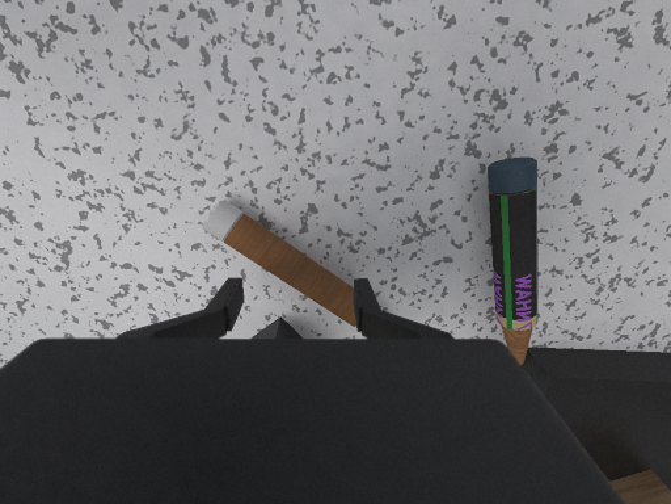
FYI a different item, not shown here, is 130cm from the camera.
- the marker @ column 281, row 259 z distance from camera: 15.2cm
